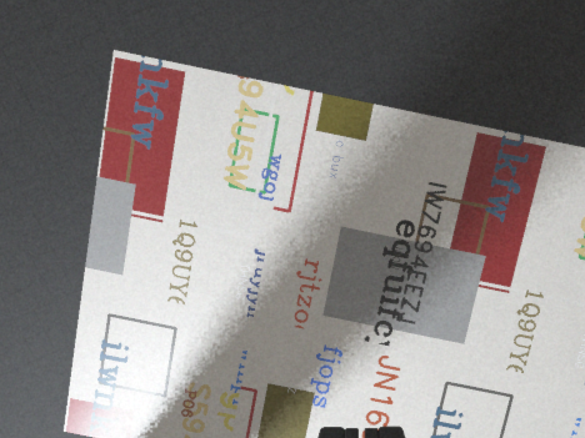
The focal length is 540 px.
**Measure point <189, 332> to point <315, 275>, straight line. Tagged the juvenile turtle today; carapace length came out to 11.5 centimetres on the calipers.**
7.6 centimetres

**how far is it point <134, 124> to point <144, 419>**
16.2 centimetres

